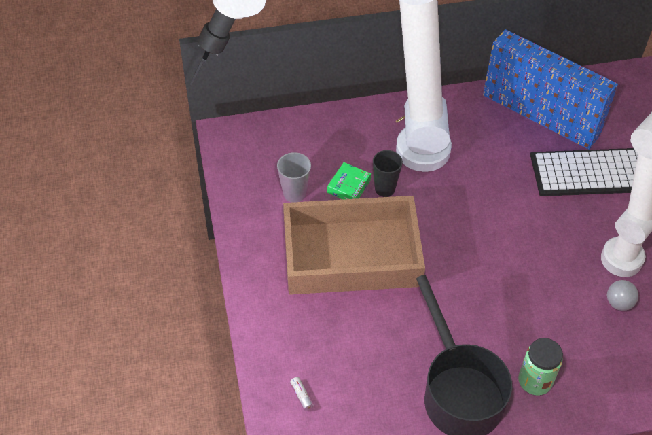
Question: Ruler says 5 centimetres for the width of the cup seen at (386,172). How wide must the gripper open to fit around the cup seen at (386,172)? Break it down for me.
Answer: Physical size = 5.0 cm (as stated)
No estimate is needed, so the answer is 5.0 cm.
